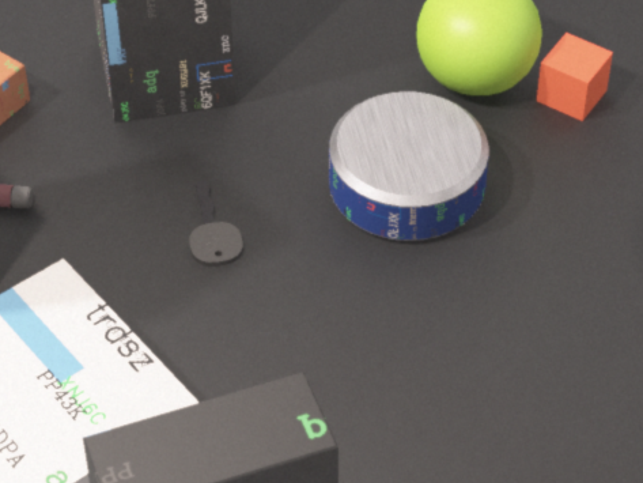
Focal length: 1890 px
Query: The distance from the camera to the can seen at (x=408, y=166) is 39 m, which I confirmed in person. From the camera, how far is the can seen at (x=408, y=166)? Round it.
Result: I think there's been a mix-up: it looks like 39 inches, not 39 m.
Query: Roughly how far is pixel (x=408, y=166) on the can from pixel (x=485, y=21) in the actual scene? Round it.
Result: roughly 4 inches
